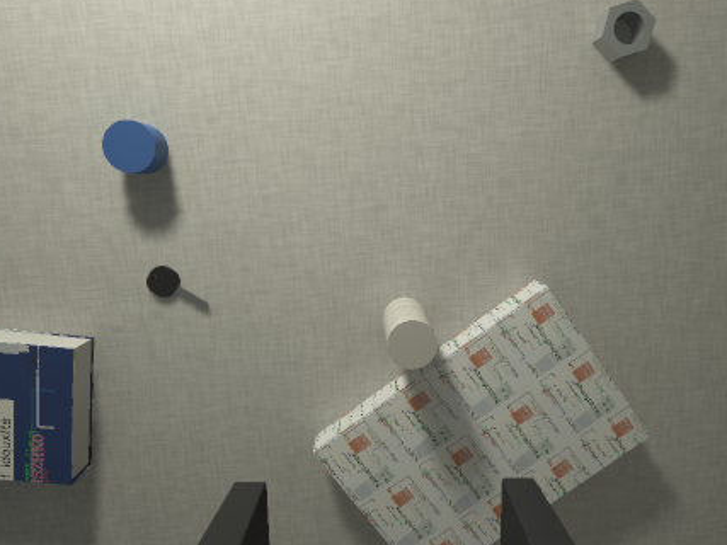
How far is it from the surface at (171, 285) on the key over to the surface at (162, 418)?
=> 123 millimeters
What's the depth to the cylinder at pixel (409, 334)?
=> 380 millimeters
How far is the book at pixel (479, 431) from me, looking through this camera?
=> 443 millimeters
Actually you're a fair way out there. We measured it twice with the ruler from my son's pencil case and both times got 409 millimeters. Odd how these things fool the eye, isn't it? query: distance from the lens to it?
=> 409 millimeters
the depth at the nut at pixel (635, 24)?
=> 379 millimeters
